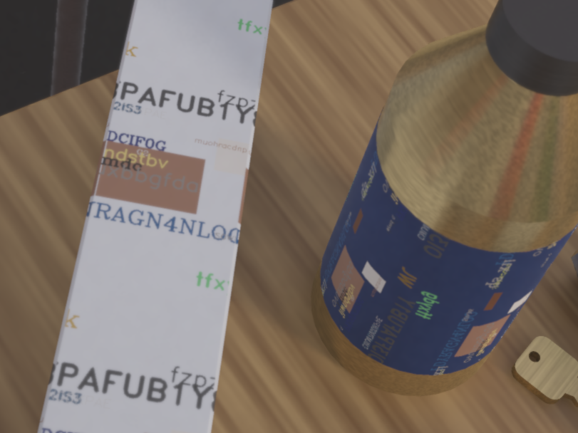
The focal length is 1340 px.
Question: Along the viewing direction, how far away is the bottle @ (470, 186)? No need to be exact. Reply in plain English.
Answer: The camera is 33 cm from the bottle @ (470, 186).

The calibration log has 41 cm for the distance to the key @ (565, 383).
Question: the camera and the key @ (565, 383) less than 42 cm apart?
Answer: yes

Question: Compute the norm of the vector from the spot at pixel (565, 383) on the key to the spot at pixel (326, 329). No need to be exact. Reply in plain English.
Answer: I get 8 cm.

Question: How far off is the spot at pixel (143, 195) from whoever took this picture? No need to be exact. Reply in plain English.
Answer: 32 cm.

